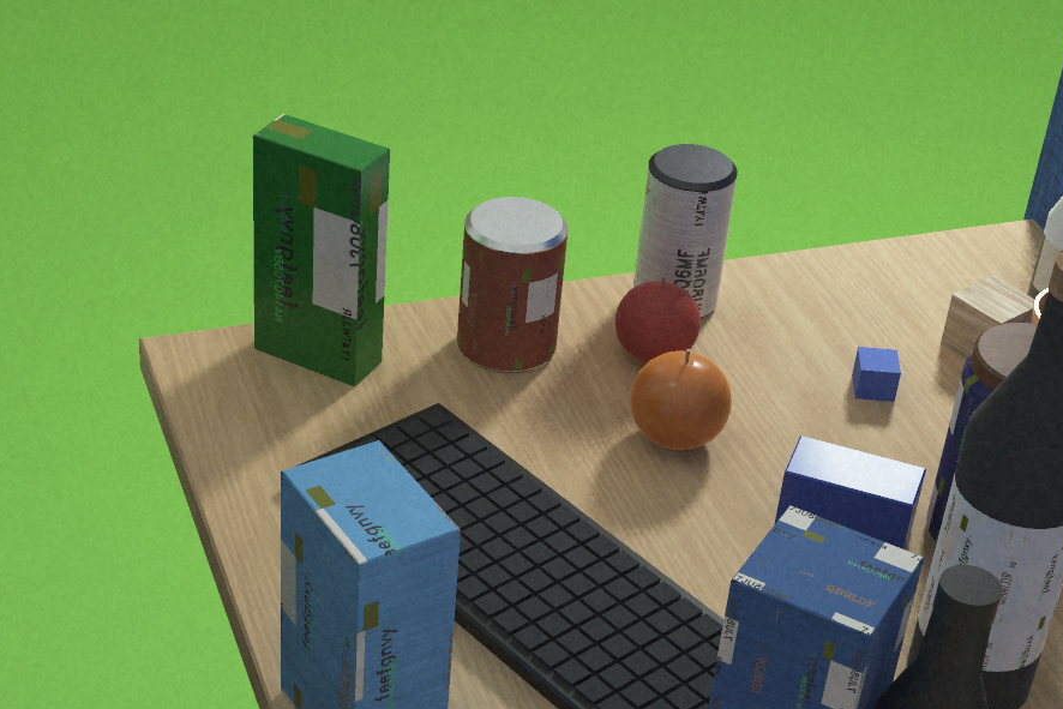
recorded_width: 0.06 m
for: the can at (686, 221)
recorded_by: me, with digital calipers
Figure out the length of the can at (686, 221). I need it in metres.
0.1 m

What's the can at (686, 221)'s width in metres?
0.06 m

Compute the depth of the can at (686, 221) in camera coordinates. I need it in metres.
1.42 m

